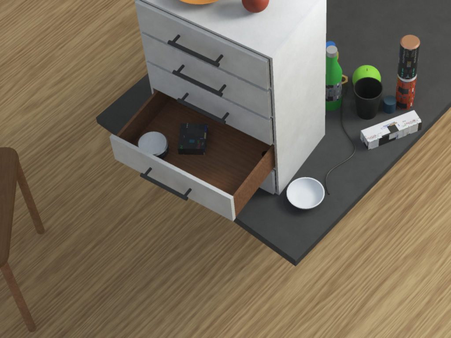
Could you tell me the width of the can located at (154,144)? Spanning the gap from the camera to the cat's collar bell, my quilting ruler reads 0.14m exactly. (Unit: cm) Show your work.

Distance from the camera: about 299.2 cm
Edge pixels: (141, 136), (168, 150)
Size in pixels = sqrt((168 - 141)^2 + (150 - 136)^2) = 30 px
Focal length: about 1110 px
True size = distance from the camera * size in pixels / focal length = 299.2 * 30 / 1110 = 8.1 cm
